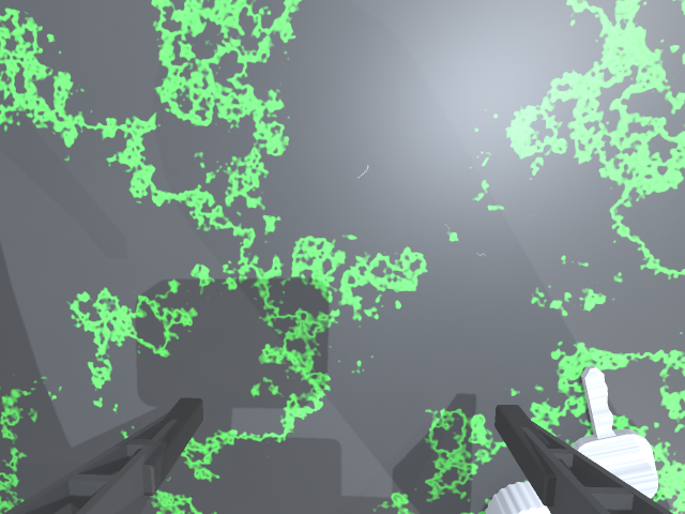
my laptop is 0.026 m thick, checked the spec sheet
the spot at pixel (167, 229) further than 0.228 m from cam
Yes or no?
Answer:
no
